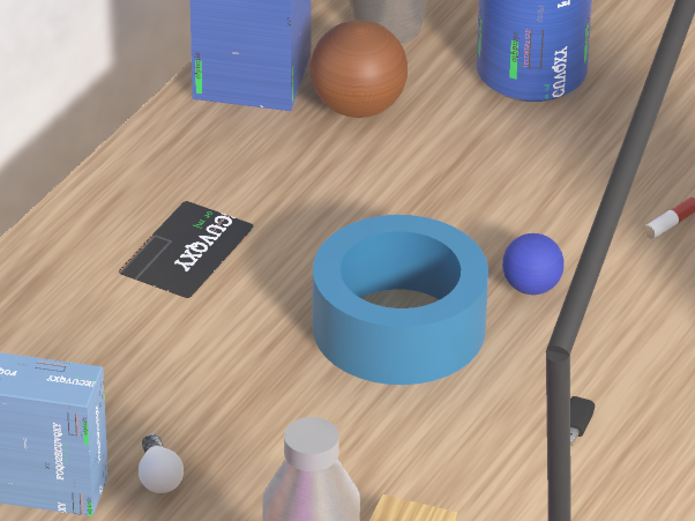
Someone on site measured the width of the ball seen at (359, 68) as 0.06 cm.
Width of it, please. About 0.06 meters, going by the photo. Is 0.06 cm a typo?
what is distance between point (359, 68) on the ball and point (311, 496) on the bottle about 0.5 meters
